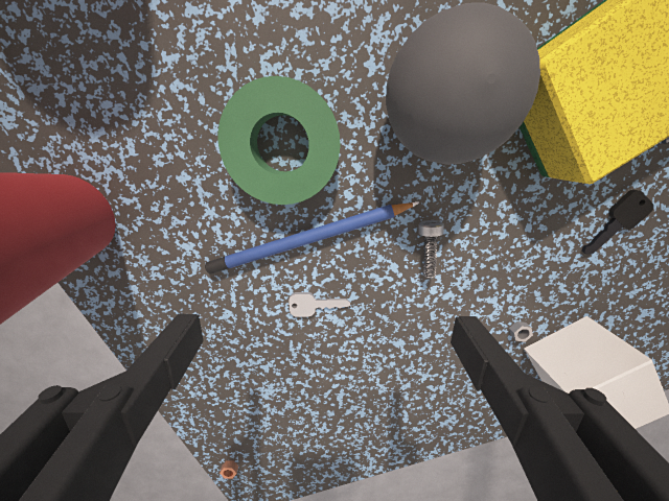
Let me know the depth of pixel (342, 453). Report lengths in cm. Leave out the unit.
27.3
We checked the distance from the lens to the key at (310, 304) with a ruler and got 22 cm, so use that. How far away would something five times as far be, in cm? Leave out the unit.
110
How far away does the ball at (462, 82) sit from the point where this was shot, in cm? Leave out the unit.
11.8
